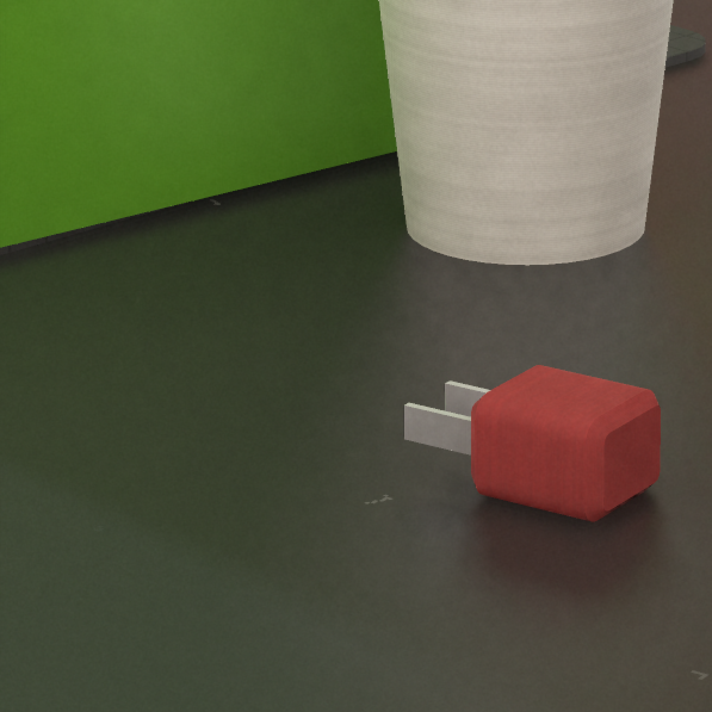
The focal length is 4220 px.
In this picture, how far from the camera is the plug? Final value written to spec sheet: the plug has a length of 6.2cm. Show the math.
Real span: about 6.2 cm (from the question)
Endpoints: (403, 406), (660, 464)
Span in pixels = sqrt((660 - 403)^2 + (464 - 406)^2) = 263 px
Depth = focal length * real span / span in pixels = 4220 * 6.2 / 263 = 99.5 cm
